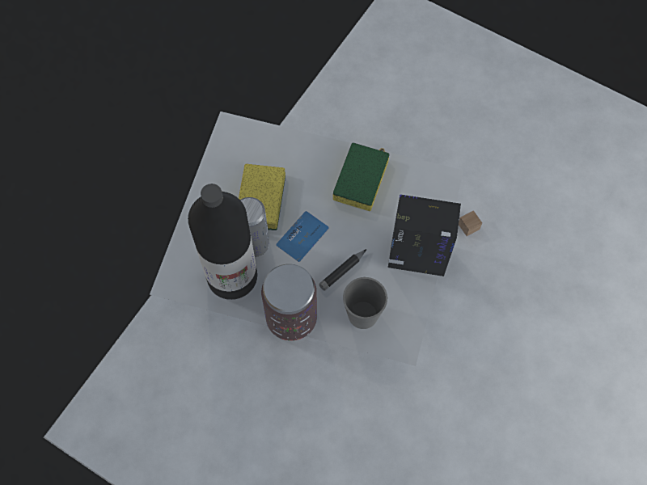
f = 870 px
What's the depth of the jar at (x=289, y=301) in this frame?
1.35 m from the camera.

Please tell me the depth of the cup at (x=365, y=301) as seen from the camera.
Maybe 1.49 m.

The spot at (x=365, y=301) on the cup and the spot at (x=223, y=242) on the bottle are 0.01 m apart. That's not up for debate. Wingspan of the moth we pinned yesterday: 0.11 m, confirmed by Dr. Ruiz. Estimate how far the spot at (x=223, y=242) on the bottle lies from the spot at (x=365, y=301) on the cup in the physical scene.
I think there's been a mix-up: it looks like 0.32 m, not 0.01 m.

